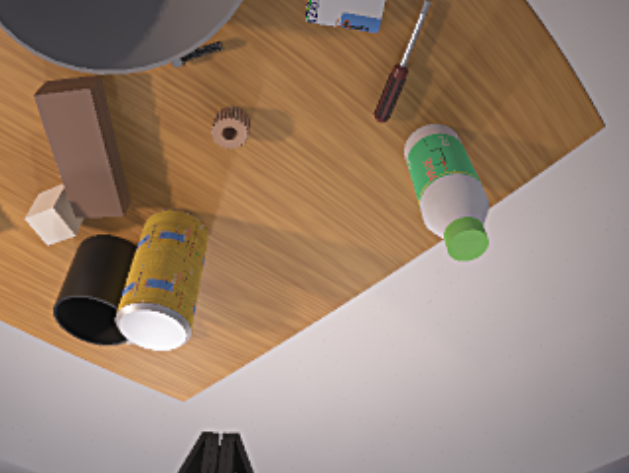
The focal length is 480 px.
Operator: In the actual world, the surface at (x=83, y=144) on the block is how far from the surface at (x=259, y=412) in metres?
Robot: approx. 2.267 meters
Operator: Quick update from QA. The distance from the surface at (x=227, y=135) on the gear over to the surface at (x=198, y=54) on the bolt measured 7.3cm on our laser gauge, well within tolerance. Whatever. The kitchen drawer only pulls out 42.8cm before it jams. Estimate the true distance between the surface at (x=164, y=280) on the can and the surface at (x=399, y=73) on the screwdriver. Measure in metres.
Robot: approx. 0.248 meters
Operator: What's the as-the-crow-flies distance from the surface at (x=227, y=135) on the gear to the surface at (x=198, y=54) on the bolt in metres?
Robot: 0.073 meters
